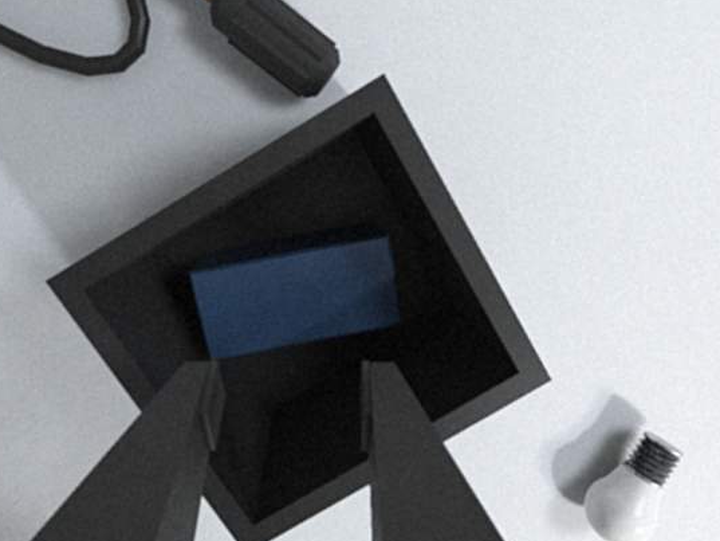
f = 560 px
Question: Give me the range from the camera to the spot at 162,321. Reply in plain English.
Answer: 6.8 inches.

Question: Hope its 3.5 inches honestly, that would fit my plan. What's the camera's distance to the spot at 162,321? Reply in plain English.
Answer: 6.8 inches.

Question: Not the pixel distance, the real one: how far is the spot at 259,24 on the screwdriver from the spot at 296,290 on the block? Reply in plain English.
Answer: Close to 3.5 inches.

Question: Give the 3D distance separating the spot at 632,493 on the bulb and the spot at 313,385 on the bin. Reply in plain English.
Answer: My estimate is 5.4 inches.

